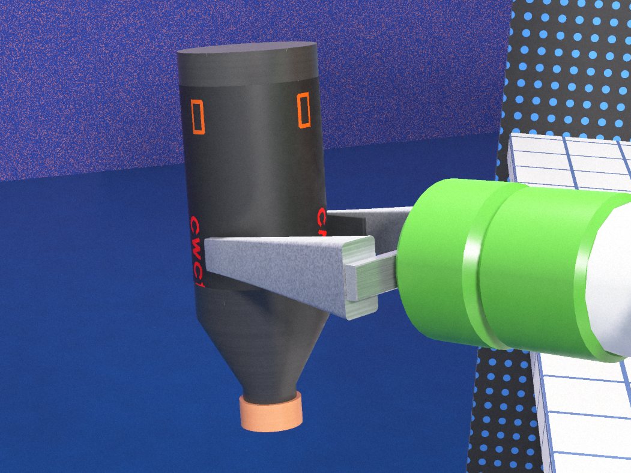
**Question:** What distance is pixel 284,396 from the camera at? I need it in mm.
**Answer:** 735 mm.

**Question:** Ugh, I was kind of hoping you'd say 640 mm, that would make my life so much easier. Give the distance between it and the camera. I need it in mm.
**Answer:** 735 mm.

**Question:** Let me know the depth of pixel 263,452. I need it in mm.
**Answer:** 2362 mm.

